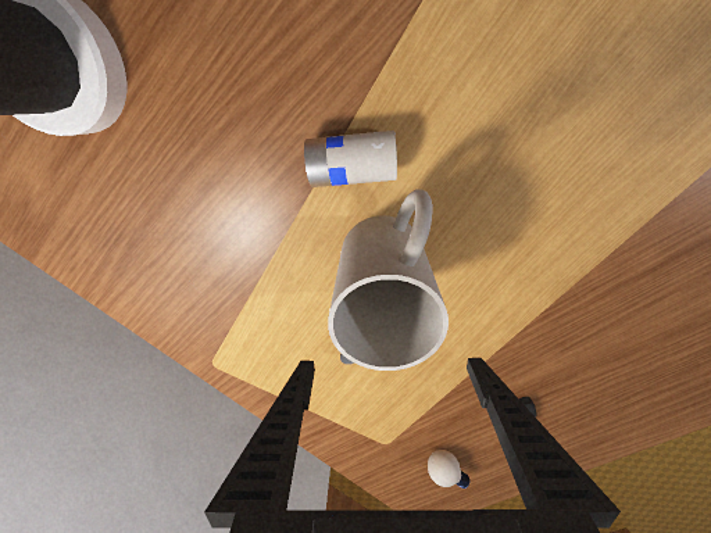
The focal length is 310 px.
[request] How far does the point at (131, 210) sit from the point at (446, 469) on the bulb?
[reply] 42.1 centimeters.
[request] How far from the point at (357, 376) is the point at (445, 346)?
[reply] 10 centimeters.
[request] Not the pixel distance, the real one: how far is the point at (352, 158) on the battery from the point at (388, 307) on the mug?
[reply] 11.9 centimeters.
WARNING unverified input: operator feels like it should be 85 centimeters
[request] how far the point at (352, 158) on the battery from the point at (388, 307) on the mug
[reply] 11.9 centimeters.
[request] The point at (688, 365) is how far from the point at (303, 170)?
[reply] 42.2 centimeters.
